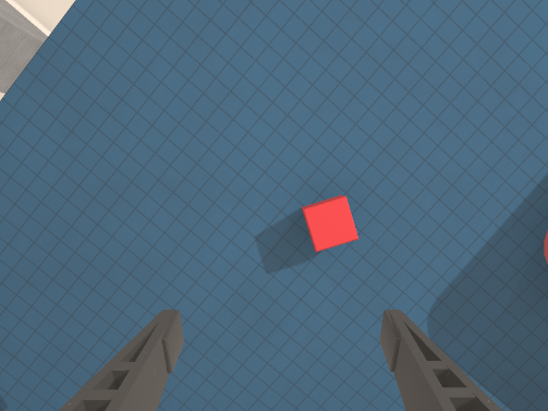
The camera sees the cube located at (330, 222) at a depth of 225 millimetres.
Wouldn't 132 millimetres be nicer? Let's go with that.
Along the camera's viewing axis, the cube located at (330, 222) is 225 millimetres out.
